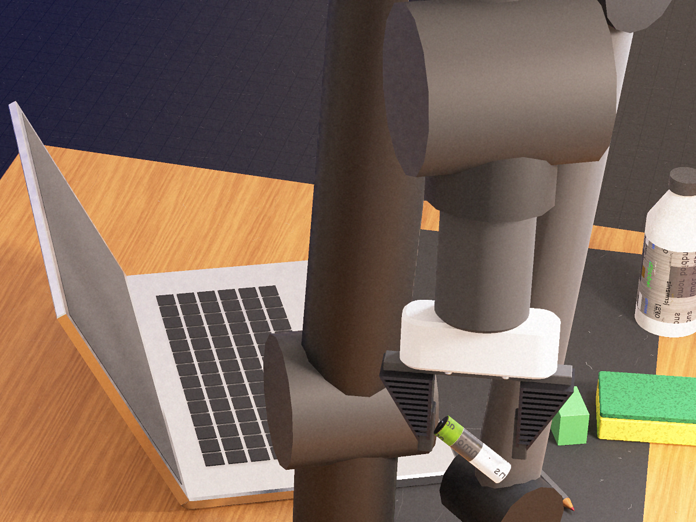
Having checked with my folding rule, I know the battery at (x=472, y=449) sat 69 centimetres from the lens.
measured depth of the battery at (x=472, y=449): 69 centimetres
